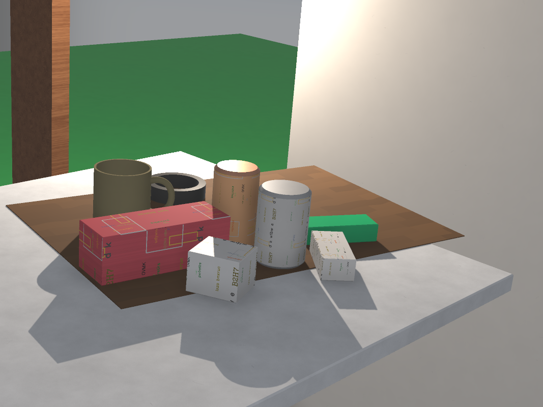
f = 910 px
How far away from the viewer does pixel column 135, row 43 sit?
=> 674.3 cm
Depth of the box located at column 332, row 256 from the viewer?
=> 124 cm
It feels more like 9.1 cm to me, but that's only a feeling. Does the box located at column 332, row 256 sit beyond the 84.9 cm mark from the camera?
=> Yep
